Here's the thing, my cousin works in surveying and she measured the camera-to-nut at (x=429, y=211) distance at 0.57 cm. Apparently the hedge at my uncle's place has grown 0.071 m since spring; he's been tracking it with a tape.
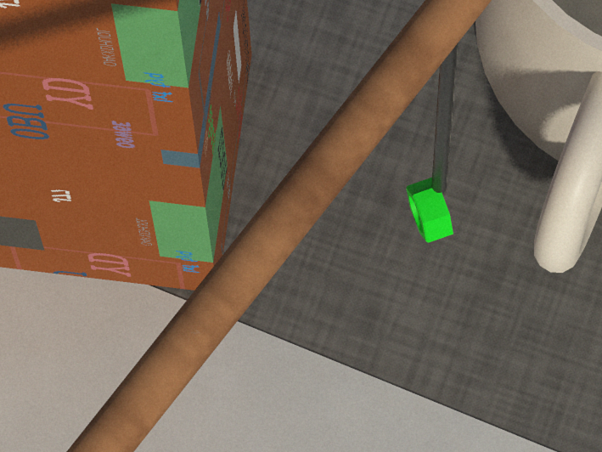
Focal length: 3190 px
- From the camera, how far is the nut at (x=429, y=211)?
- That 0.57 cm doesn't fit this picture. I'd estimate 0.57 m.
